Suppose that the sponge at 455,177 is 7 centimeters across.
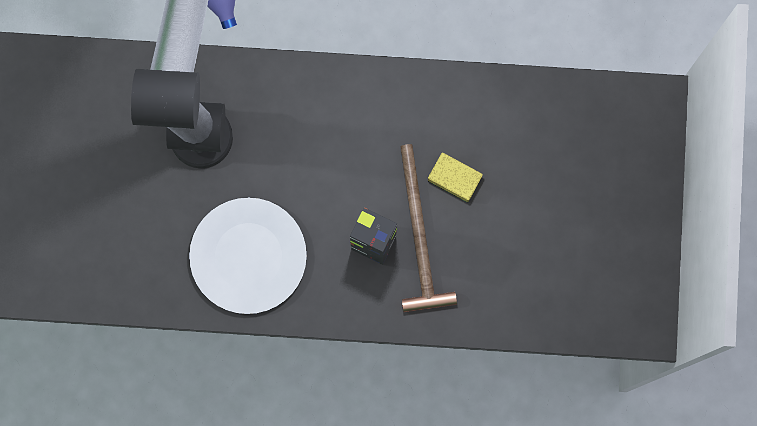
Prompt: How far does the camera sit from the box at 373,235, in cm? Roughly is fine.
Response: 394 centimeters

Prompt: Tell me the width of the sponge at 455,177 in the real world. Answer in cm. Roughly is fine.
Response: 7 centimeters

